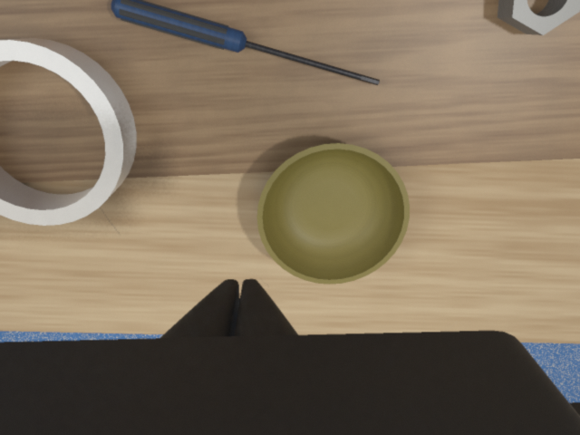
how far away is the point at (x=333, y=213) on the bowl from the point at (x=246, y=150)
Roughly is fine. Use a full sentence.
Taking depth into account, the point at (x=333, y=213) on the bowl and the point at (x=246, y=150) are 0.06 m apart.

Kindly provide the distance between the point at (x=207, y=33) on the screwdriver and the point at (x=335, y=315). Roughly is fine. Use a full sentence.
The distance from the point at (x=207, y=33) on the screwdriver to the point at (x=335, y=315) is 0.19 m.

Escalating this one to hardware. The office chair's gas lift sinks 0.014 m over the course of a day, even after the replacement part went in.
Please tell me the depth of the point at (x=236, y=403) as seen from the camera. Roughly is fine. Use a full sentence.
The distance between the lens and the point at (x=236, y=403) is 0.05 m.

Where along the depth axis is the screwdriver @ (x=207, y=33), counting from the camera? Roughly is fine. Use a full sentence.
In camera coordinates, the screwdriver @ (x=207, y=33) has a depth of 0.23 m.

